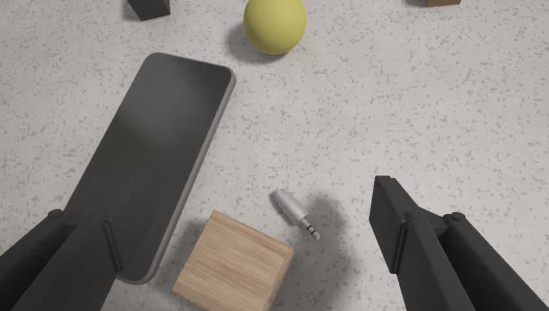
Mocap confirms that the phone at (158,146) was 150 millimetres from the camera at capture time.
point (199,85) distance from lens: 160 millimetres.
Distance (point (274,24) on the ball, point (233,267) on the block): 103 millimetres.
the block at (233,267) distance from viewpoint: 104 millimetres.
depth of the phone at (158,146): 150 millimetres.
